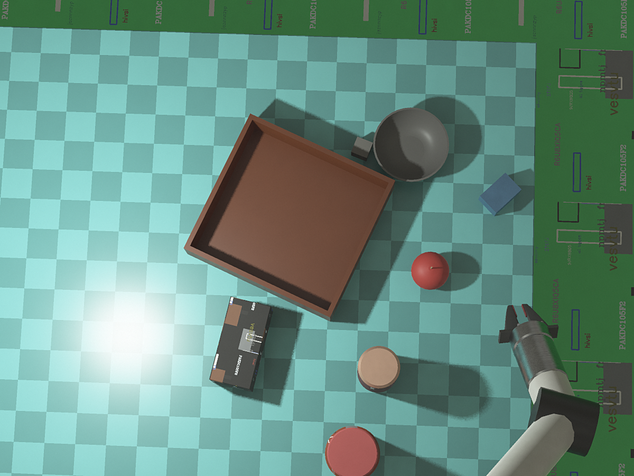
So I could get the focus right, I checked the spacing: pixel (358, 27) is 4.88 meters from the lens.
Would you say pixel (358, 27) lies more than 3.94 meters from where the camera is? Yep
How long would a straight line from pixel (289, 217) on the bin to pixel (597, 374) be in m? It comes to 1.64 meters.
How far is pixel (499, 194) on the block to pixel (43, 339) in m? Straight line: 1.1 meters.
